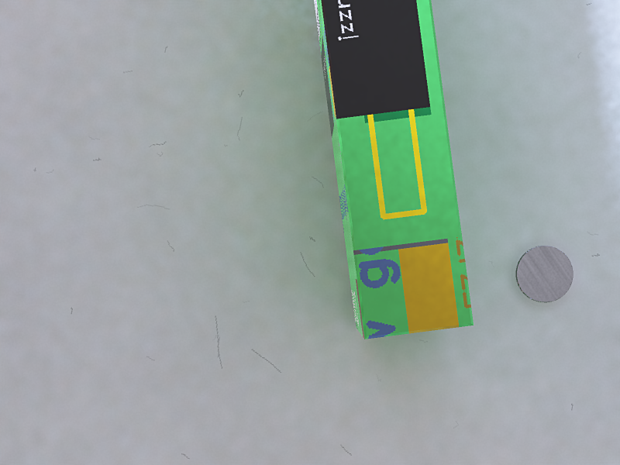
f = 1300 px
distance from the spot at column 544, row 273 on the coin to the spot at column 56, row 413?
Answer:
My estimate is 0.201 meters.
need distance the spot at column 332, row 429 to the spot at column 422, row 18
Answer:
About 0.172 meters apart.
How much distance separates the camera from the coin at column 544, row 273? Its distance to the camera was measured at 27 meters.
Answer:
I think there's been a mix-up: it looks like 0.516 meters, not 27 meters.
